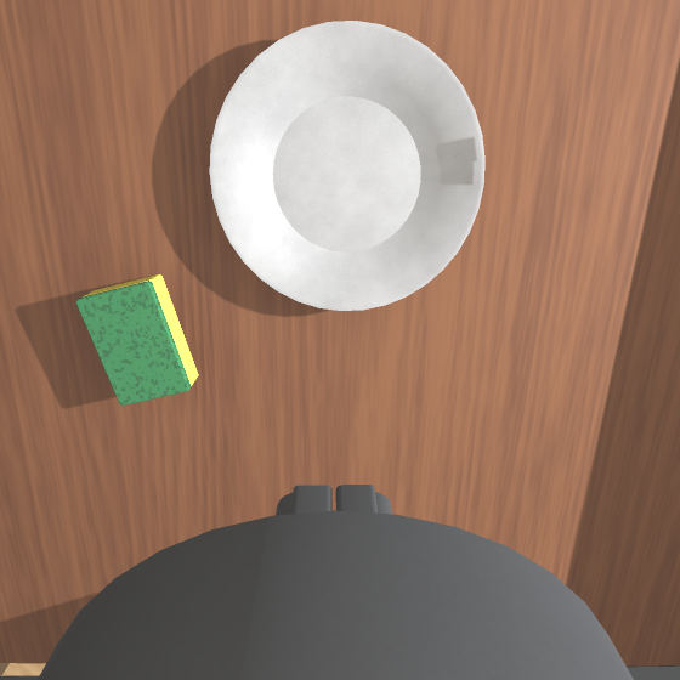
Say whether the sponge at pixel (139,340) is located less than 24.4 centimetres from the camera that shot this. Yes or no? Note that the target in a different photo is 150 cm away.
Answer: no
